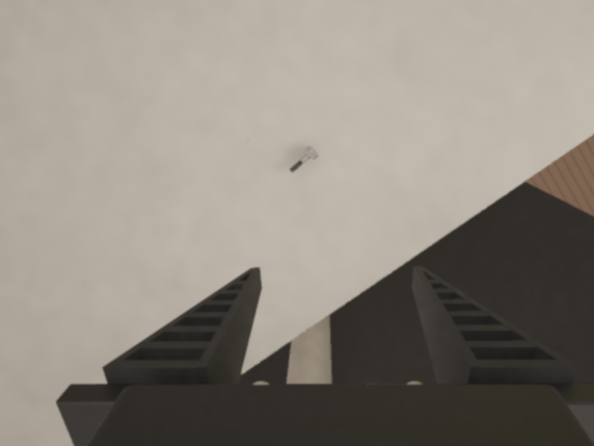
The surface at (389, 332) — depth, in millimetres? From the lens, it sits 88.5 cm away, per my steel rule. 885 mm
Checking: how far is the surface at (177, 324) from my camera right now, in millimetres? 110 mm
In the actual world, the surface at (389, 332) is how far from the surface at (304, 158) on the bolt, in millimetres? 656 mm
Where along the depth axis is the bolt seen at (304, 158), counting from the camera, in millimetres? 366 mm
